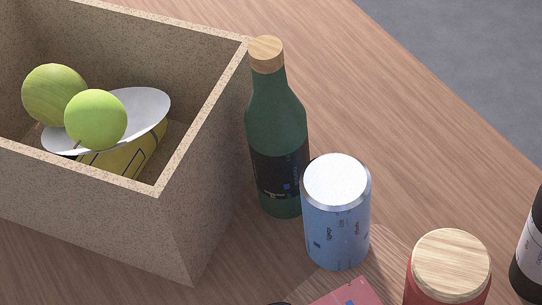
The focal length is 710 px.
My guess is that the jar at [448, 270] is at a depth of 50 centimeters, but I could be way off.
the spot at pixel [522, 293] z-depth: 68.5 centimeters.
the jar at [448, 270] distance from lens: 56.8 centimeters.
